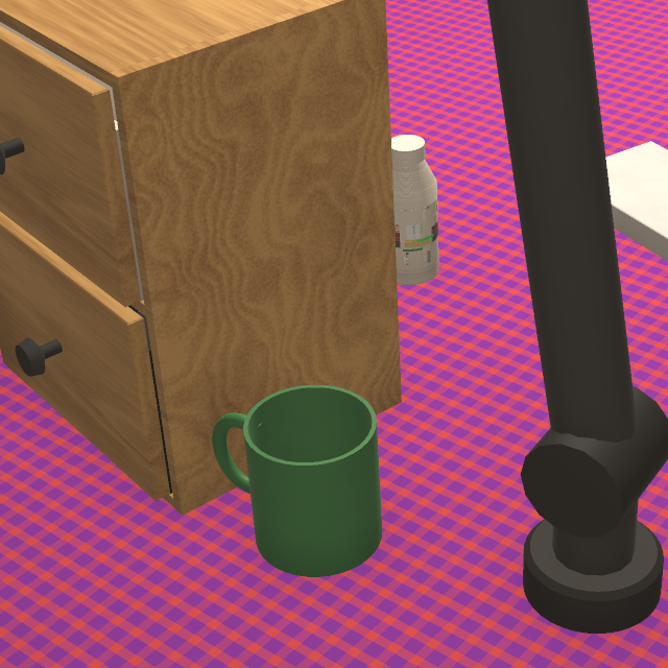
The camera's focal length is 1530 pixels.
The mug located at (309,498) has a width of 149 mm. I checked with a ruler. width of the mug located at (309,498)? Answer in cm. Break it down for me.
Actual size = 14.9 cm (as stated)
No estimate is needed, so the answer is 14.9 cm.
